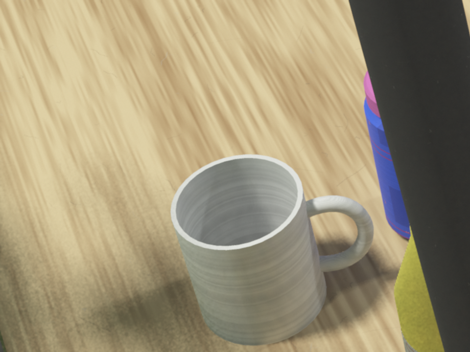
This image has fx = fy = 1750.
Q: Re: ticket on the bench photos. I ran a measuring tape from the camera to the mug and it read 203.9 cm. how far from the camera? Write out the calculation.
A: Depth ≈ 203.9 cm (from the question)
No estimate is needed, so the answer is 203.9 cm.
